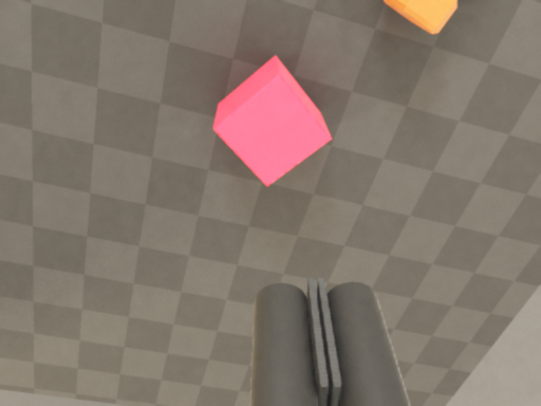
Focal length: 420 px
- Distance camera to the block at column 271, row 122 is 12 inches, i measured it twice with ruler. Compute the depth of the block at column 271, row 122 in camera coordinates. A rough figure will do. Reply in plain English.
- 12 inches, going by the figure you gave.
